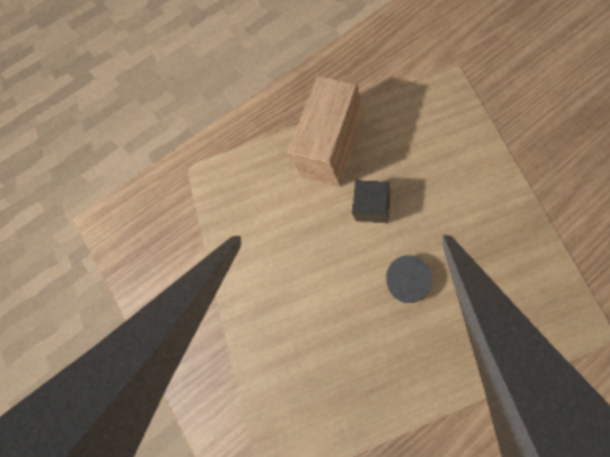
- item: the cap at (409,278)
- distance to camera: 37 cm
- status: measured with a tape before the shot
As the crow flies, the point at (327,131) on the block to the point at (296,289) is 15 cm.
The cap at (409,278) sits 37 cm from the camera.
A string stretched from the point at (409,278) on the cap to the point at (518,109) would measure 21 cm.
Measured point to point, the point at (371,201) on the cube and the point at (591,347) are 22 cm apart.
